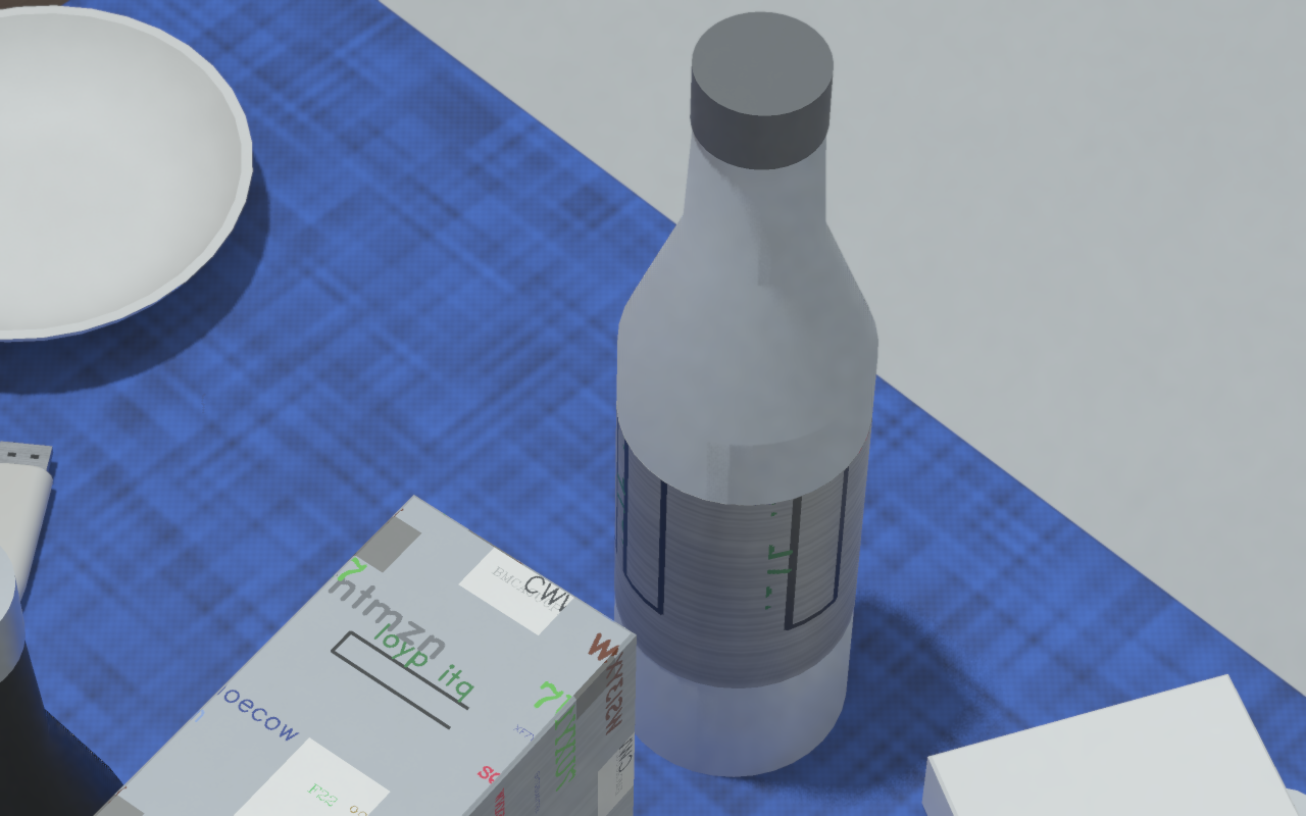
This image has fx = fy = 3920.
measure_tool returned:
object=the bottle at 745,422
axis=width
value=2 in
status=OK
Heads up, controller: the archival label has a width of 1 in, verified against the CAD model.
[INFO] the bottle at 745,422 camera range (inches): 30
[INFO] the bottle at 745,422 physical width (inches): 2
